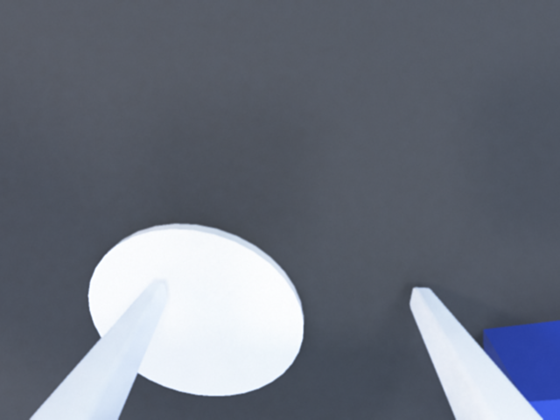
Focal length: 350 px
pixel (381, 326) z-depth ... 13.8 cm
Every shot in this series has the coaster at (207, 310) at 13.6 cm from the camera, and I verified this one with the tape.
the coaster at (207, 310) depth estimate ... 13.6 cm
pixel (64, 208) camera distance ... 12.5 cm
